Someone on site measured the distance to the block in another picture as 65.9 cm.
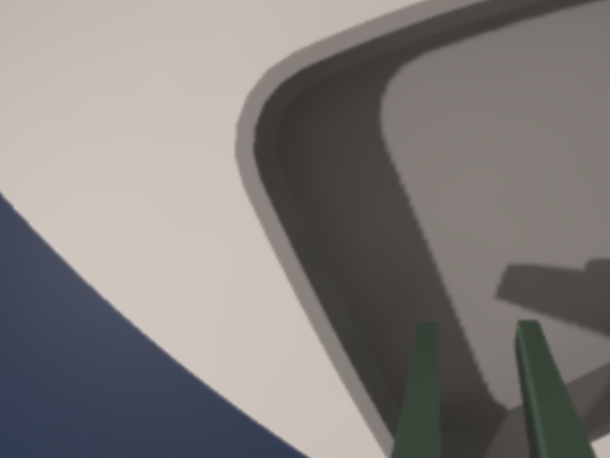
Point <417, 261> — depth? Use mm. Approx. 131 mm.
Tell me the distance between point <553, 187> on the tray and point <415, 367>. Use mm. Approx. 68 mm.
